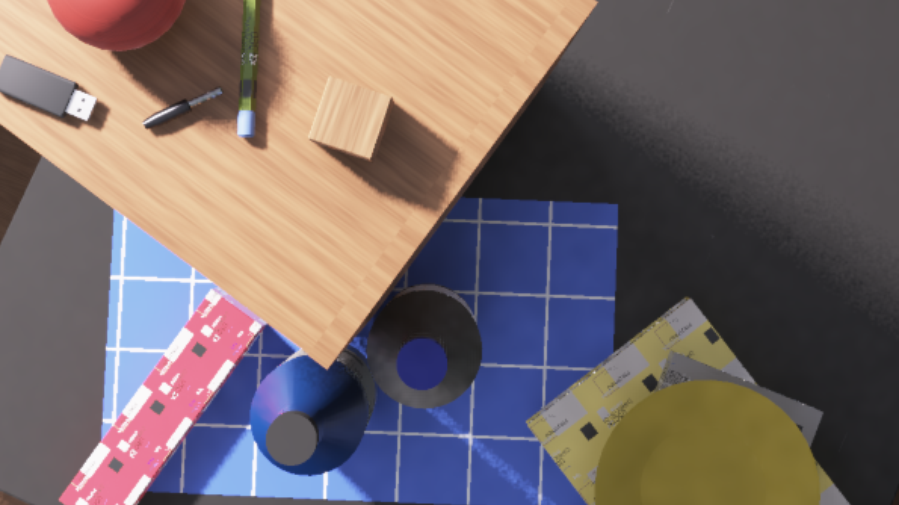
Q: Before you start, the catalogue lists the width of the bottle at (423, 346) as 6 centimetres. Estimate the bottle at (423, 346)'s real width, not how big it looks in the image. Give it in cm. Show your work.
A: True span: about 6.0 cm (your figure)
So the width is 6.0 cm.
